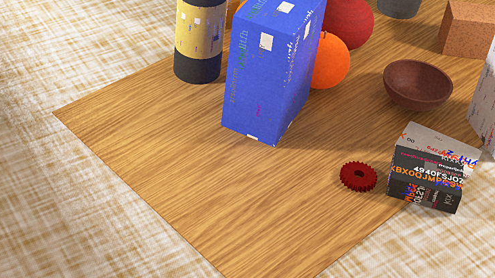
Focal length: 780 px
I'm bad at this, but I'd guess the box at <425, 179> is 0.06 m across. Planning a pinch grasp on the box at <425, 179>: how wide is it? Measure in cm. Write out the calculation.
Distance ≈ 80.8 cm
Edge pixels: (390, 170), (461, 188)
Size in the image = √((461 − 390)² + (188 − 170)²) = 73 px
Real size = distance × size in the image ÷ focal length = 80.8 × 73 ÷ 780 = 7.6 cm
